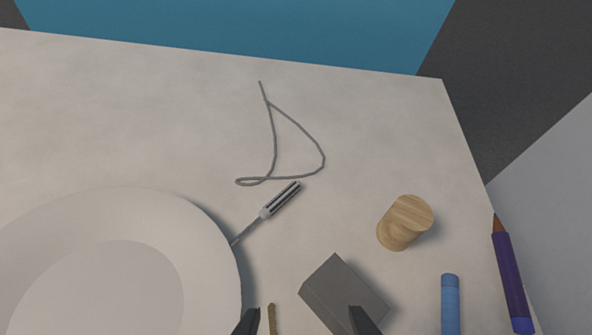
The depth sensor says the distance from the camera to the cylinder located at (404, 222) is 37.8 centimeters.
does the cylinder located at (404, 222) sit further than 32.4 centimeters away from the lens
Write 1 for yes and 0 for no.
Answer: 1
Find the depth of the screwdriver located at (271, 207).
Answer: 42.4 centimeters
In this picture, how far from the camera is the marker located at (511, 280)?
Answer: 40.4 centimeters
